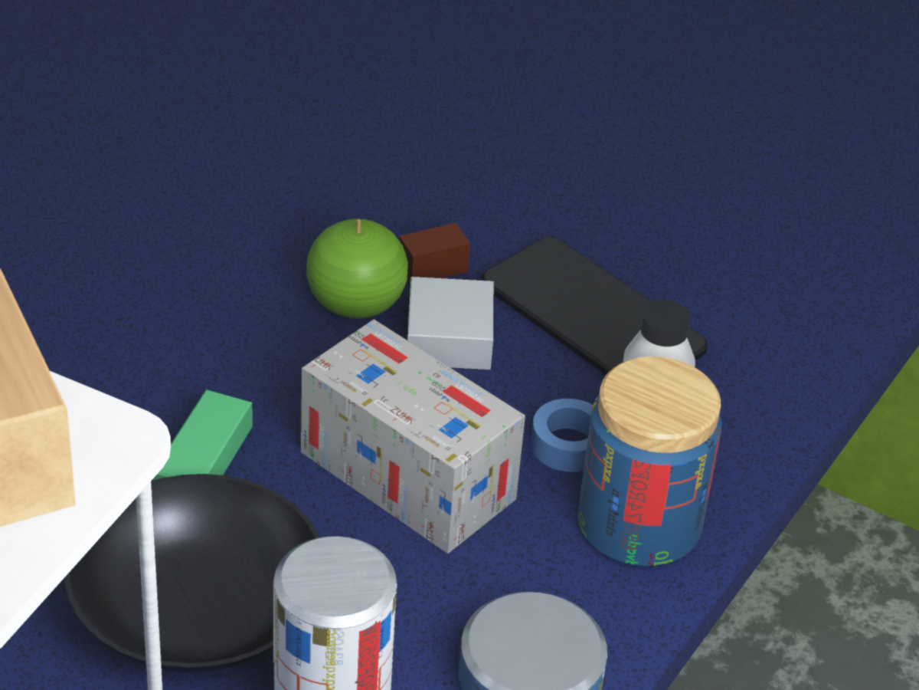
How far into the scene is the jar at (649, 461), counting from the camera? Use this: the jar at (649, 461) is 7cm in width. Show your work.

Actual size ≈ 7.0 cm (from the question)
Edge pixels: (586, 452), (713, 469)
Size in the image = √((713 − 586)² + (469 − 452)²) = 128 px
Focal length ≈ 2100 px
Distance from the camera = focal length × actual size / size in the image = 2100 × 7.0 / 128 = 114.8 cm
